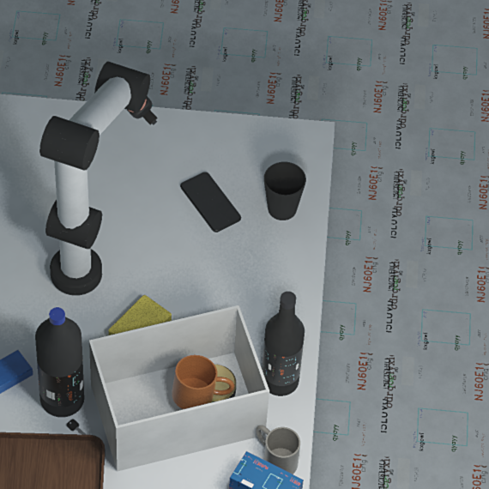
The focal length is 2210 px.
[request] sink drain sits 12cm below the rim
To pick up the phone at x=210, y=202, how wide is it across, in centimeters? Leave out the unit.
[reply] 7
